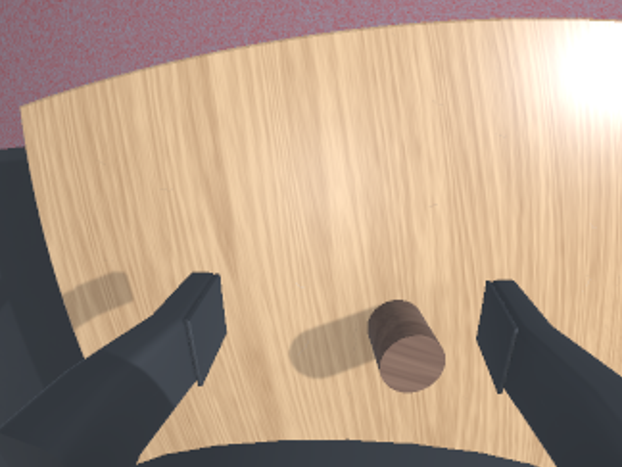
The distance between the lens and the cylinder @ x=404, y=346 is 23.5 centimeters.
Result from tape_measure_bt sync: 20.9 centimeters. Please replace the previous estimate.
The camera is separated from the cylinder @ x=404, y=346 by 20.9 centimeters.
